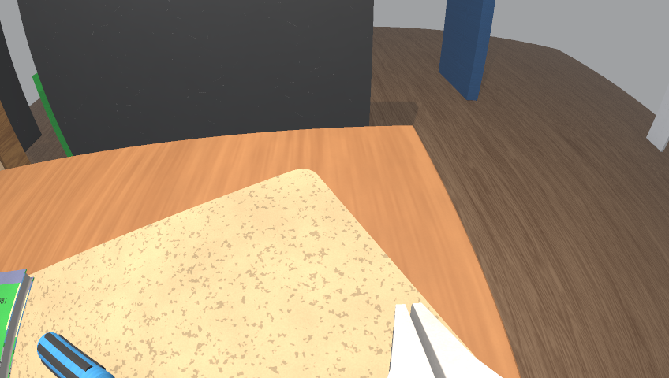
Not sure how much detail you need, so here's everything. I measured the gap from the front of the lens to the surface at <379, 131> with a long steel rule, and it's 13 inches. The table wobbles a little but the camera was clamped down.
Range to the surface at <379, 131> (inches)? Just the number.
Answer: 13
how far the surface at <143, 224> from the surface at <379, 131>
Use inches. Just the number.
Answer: 10.1
